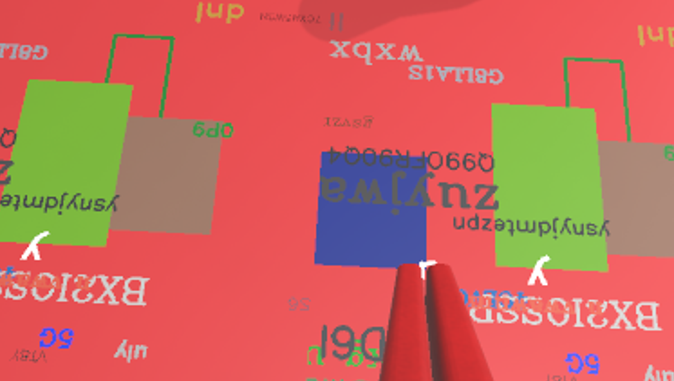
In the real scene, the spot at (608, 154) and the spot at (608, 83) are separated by 0.038 metres, point to point.
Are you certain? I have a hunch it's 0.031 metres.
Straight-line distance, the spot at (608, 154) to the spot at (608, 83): 0.038 metres.
